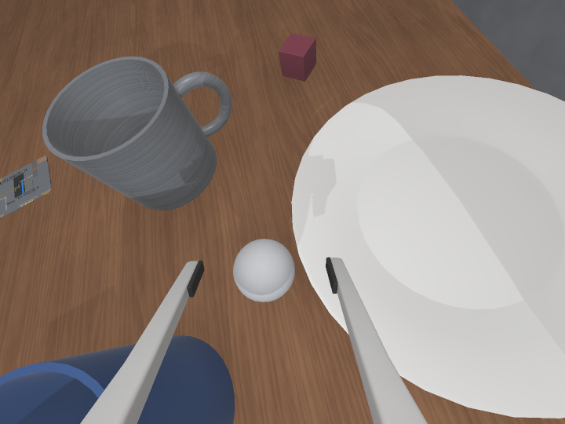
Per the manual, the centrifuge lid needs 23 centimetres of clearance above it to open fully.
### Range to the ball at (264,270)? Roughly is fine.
15 centimetres

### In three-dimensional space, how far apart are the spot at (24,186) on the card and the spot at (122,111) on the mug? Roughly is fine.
15 centimetres

